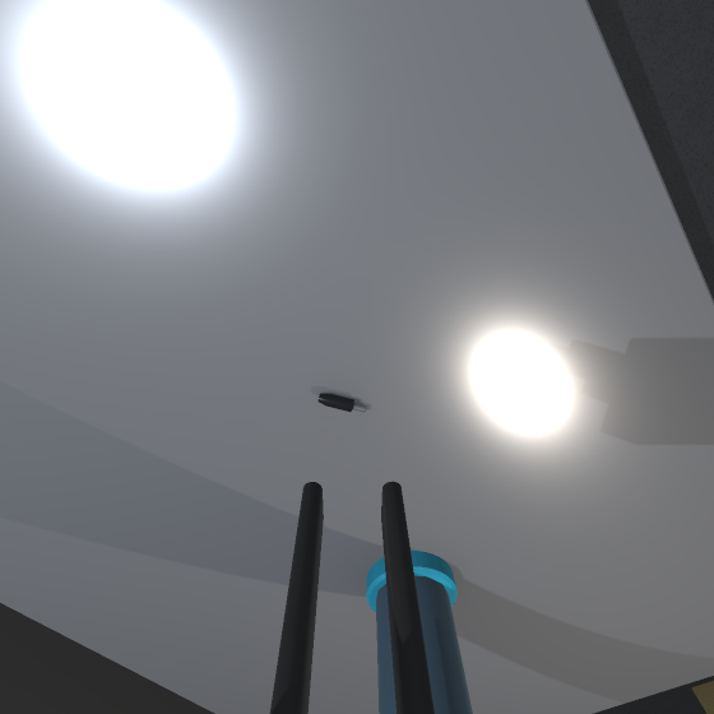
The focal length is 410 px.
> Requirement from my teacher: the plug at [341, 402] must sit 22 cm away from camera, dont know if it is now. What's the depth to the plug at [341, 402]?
31.1 cm from the camera.
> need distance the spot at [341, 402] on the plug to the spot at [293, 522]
My estimate is 14.9 cm.
